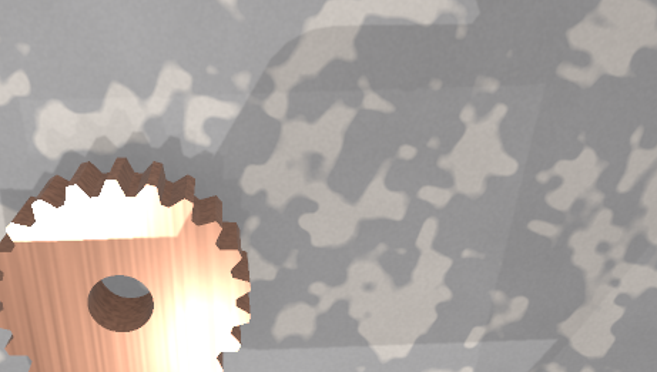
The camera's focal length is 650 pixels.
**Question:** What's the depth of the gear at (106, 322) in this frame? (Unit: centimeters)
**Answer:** 10.5

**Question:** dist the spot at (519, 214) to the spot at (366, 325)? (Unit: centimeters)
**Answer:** 3.4

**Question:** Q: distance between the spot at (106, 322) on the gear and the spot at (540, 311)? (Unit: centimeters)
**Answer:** 8.2

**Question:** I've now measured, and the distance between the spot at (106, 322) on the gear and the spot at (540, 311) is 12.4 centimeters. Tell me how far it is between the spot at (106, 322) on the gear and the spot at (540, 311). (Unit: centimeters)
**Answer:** 12.4

